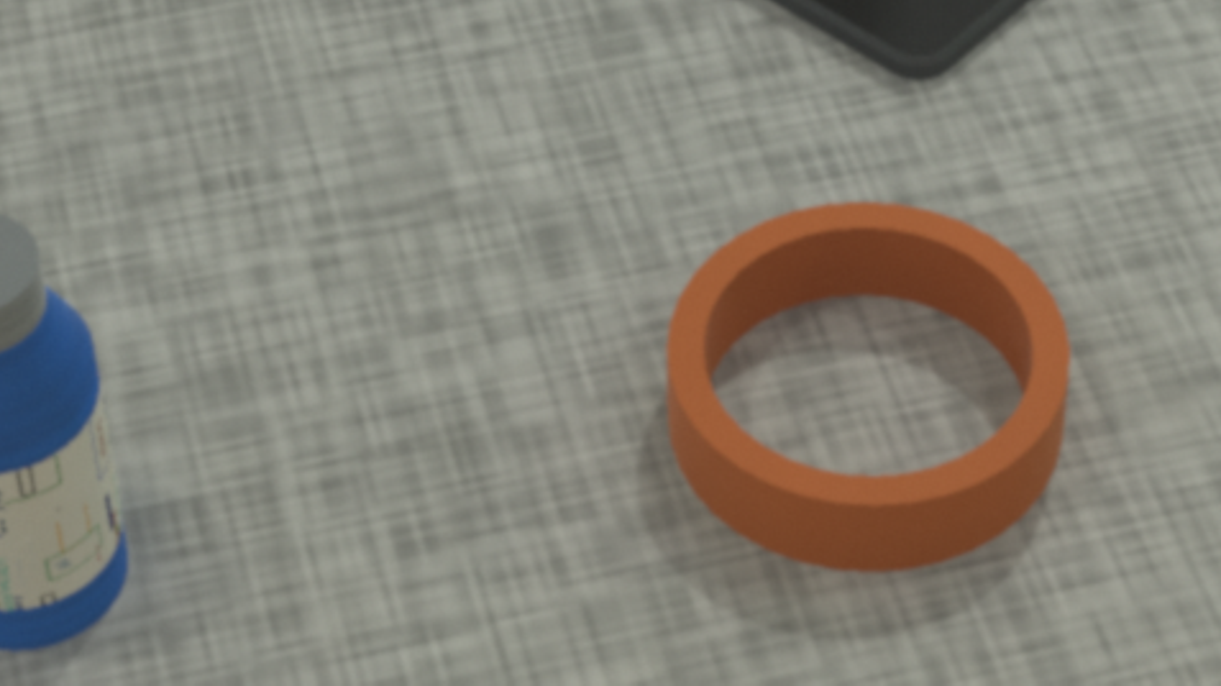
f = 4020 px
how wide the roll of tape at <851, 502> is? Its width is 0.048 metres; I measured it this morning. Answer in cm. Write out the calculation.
Physical size = 4.8 cm (from the question)
So the width is 4.8 cm.
